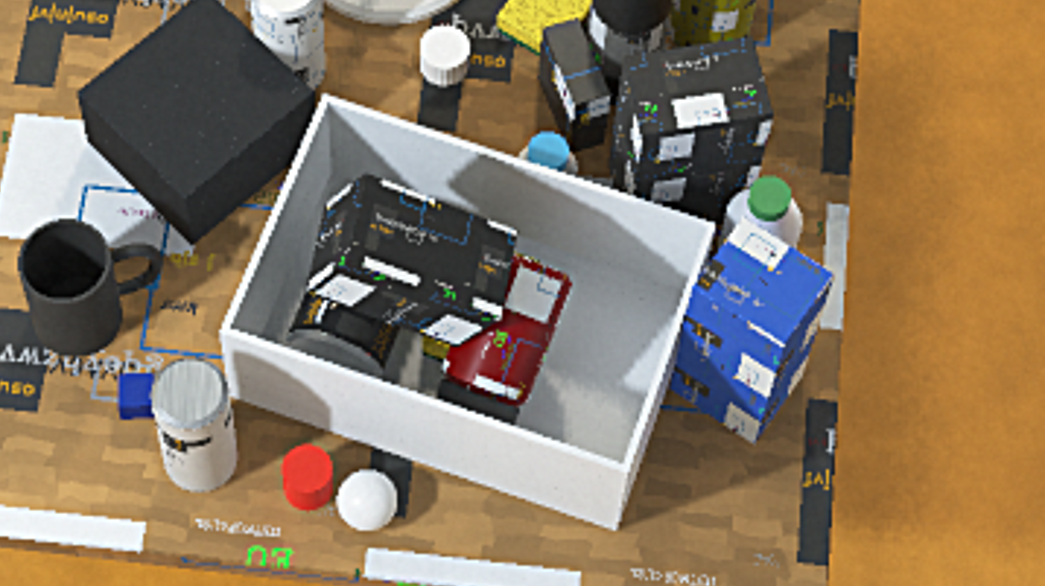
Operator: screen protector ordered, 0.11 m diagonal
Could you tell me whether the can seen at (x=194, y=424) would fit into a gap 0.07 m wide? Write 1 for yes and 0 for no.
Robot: 1
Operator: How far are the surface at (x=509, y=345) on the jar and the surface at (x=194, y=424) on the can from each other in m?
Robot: 0.23 m or so.
